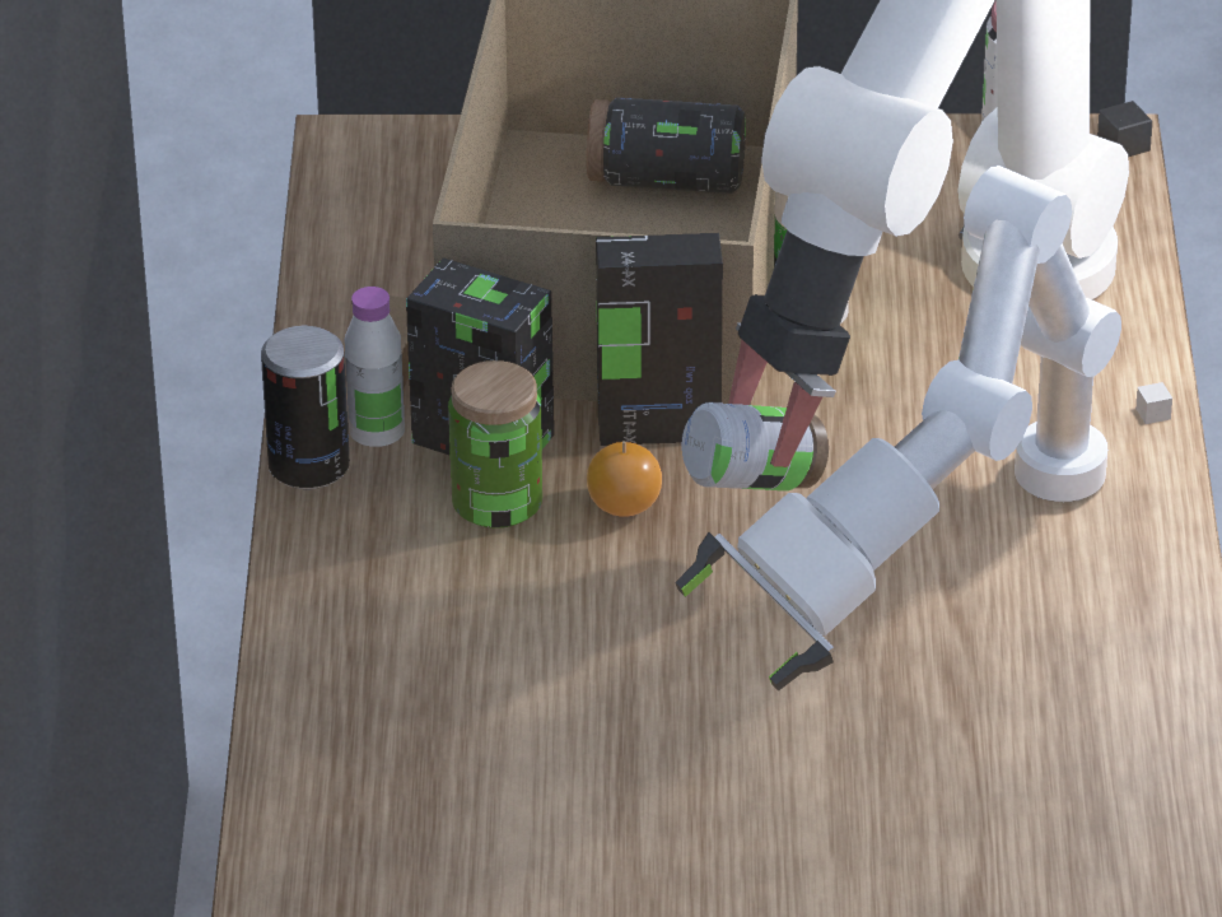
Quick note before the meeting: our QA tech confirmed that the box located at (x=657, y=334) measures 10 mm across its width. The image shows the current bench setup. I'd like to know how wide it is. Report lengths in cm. That 10 mm doesn't fit this picture. I'd estimate 10cm.
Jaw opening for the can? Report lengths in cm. 6cm
